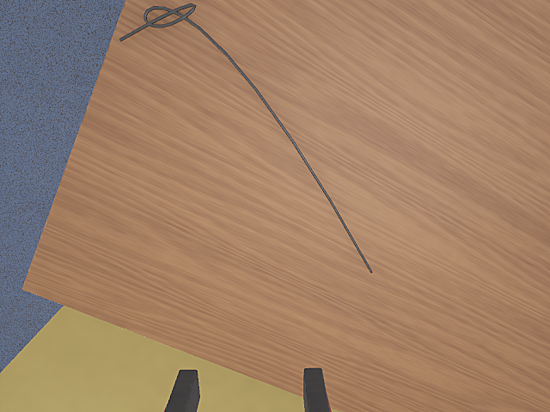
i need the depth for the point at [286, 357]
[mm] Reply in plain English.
Roughly 456 mm from the viewpoint.

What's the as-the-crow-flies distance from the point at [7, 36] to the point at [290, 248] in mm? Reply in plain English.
My estimate is 1043 mm.

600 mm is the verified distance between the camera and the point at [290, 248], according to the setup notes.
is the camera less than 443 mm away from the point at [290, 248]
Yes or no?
no

